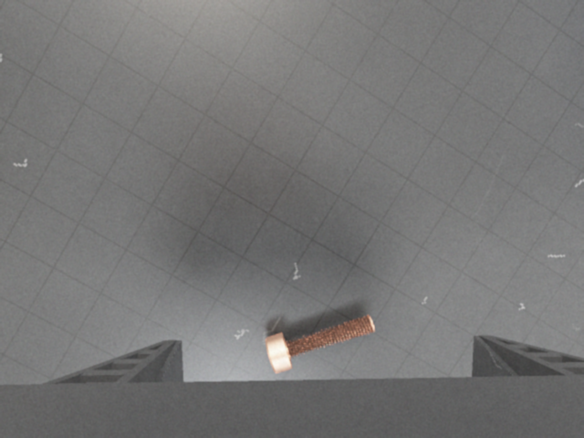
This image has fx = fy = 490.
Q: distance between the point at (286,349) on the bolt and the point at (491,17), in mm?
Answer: I'd say 121 millimeters.
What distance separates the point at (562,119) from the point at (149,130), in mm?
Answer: Roughly 130 millimeters in a straight line.
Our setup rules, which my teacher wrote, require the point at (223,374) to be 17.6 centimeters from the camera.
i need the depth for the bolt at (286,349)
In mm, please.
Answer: Maybe 153 millimeters.
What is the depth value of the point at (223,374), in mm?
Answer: The camera is 161 millimeters from the point at (223,374).
